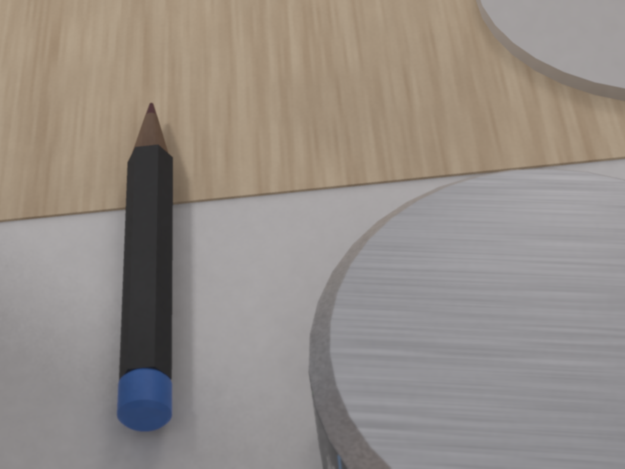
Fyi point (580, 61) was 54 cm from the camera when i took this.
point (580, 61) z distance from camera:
54 cm
